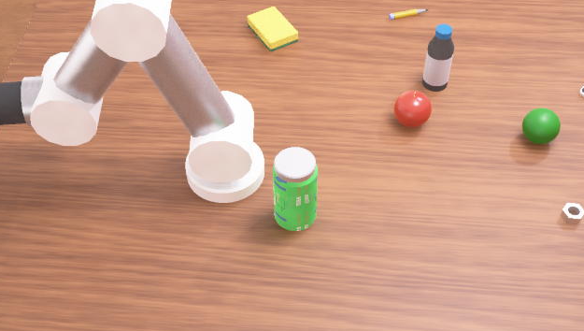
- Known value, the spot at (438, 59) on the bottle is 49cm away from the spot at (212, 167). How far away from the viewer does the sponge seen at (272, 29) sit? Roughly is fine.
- 165cm.
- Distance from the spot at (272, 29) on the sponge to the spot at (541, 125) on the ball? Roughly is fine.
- 58cm.
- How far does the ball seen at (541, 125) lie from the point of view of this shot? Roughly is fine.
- 141cm.
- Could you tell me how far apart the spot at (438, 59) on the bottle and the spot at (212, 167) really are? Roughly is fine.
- 49cm.
